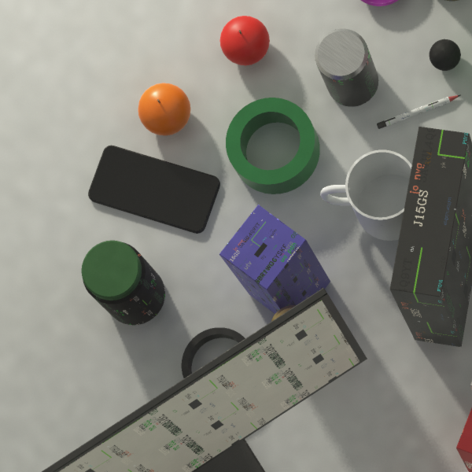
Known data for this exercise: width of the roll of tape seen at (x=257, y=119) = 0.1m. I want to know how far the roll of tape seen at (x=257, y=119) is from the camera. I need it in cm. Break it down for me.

True size = 10.0 cm (given)
Edges: (234, 169), (311, 122)
Apparent size = sqrt((311 - 234)**2 + (169 - 122)**2) = 90 px
Focal length ~ 2490 px
Depth = focal length * true size / apparent size = 2490 * 10.0 / 90 = 276.7 cm
